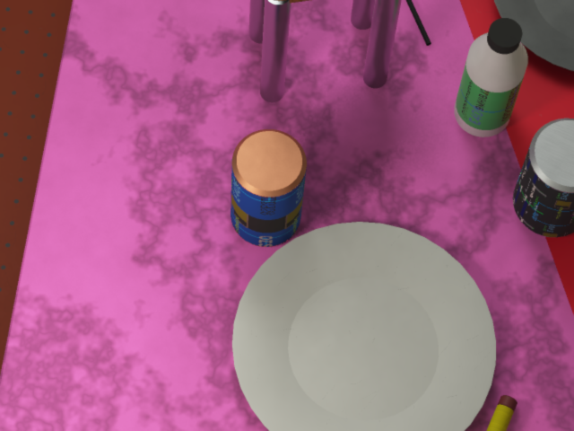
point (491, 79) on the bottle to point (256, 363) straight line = 1 ft.
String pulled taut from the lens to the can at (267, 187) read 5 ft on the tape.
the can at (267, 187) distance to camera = 5 ft.
